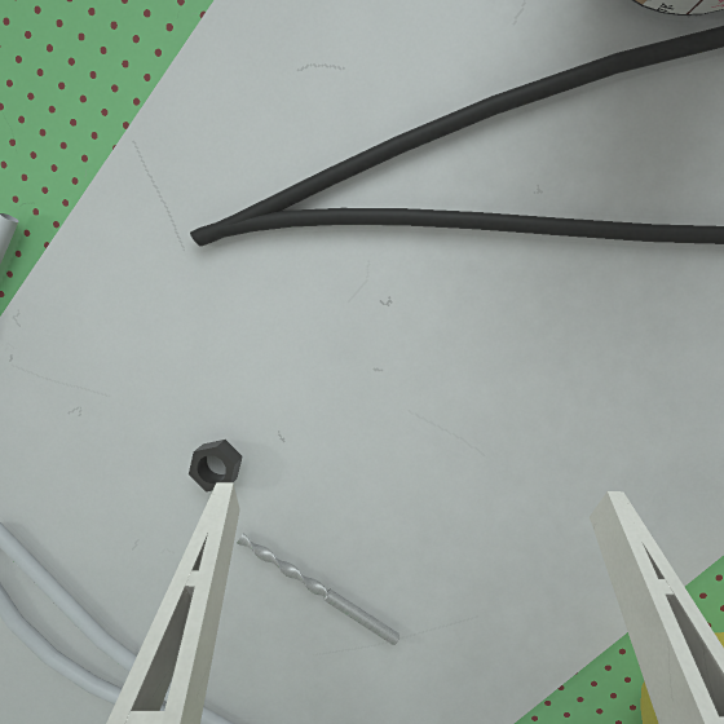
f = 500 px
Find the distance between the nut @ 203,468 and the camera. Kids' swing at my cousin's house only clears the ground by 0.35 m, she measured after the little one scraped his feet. Roughly 0.189 m
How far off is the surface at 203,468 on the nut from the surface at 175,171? Roughly 0.107 m
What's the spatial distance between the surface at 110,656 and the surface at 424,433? Roughly 0.16 m
